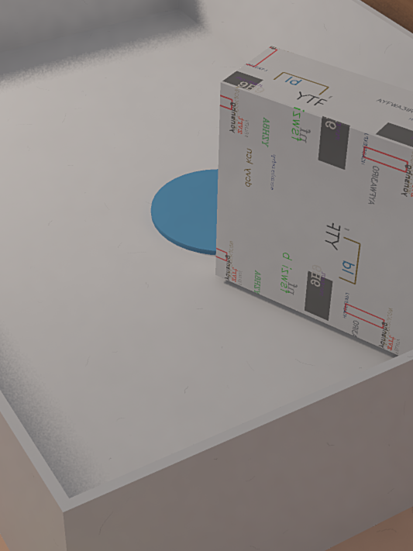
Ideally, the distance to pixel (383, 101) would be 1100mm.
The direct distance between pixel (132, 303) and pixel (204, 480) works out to 259mm.
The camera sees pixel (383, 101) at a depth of 660mm.
